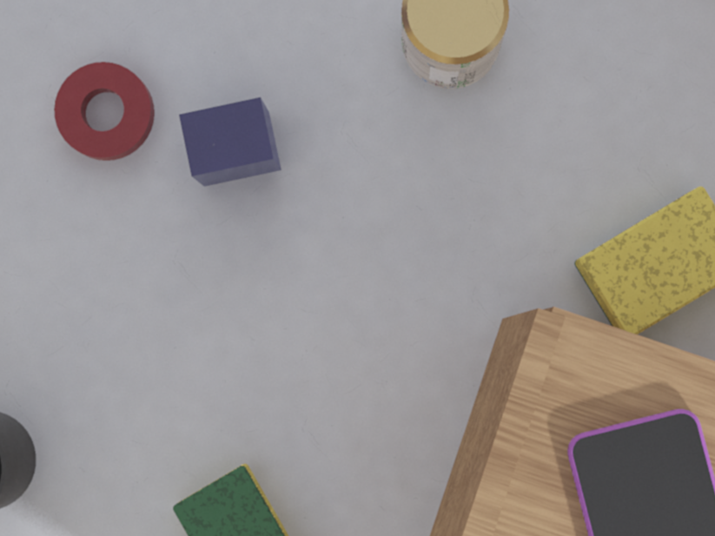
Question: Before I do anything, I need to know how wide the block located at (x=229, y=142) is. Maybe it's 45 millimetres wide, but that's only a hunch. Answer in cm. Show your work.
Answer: Distance from the camera ≈ 111.0 cm
Opposite edges: (186, 151), (272, 133)
Size in the image = √((272 - 186)² + (151 - 133)²) = 88 px
Focal length ≈ 1580 px
Physical size = distance from the camera · size in the image / focal length = 111.0 · 88 / 1580 = 6.2 cm
